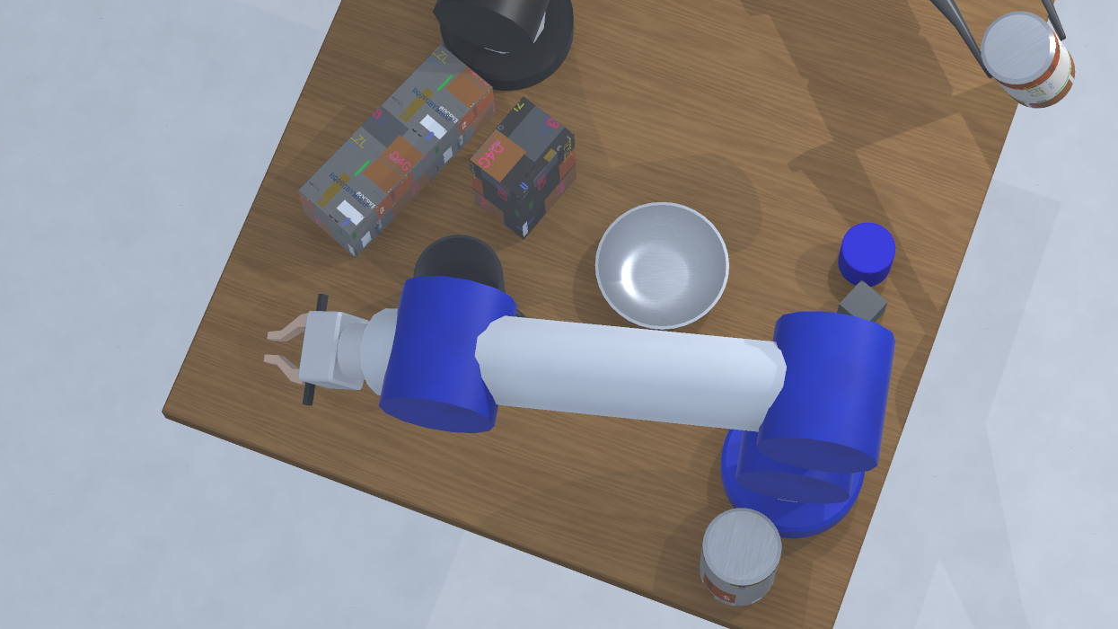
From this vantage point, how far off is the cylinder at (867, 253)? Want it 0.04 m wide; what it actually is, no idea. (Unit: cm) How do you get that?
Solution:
Actual size ≈ 5.2 cm
Opposite edges: (840, 248), (891, 261)
Size in pixels = √((891 − 840)² + (261 − 248)²) = 53 px
Focal length ≈ 2670 px
Distance from the camera = focal length × actual size / size in pixels = 2670 × 5.2 / 53 = 262.0 cm
